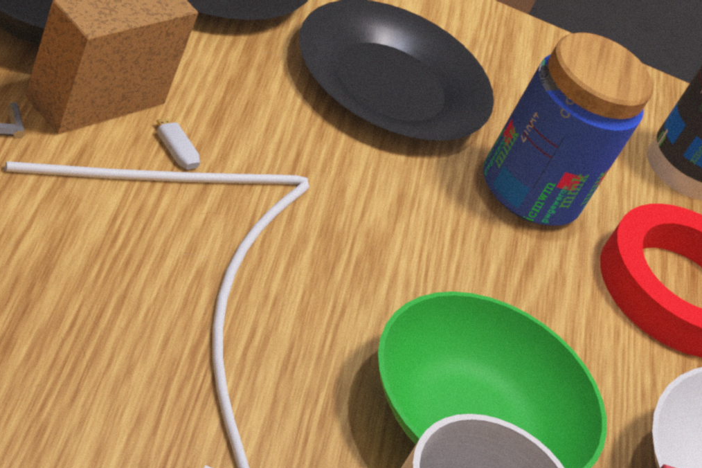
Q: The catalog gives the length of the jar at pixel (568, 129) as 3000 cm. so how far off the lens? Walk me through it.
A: 3000 cm can't be right, so I'll go by the picture.
Physical size ~ 12.4 cm
Endpoints: (512, 212), (620, 45)
Size in pixels = sqrt((620 - 512)**2 + (212 - 45)**2) = 199 px
Focal length ~ 1550 px
Distance from the camera = focal length * physical size / size in pixels = 1550 * 12.4 / 199 = 96.6 cm
